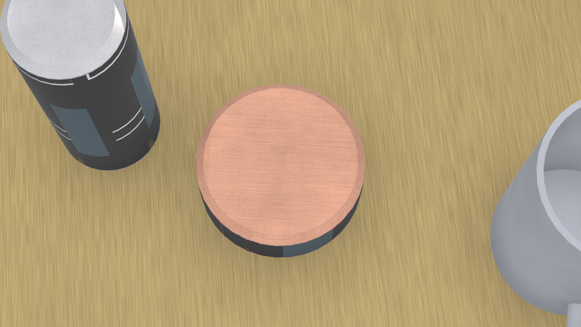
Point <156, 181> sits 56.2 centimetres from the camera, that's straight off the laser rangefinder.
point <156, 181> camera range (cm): 56.2
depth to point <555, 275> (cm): 48.3
